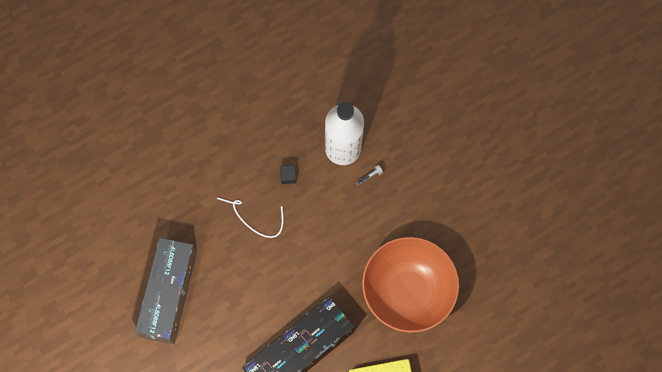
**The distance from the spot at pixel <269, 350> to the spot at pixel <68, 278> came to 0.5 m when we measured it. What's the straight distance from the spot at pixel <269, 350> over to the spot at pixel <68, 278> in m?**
0.5 m

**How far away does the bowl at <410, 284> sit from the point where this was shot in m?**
about 2.6 m

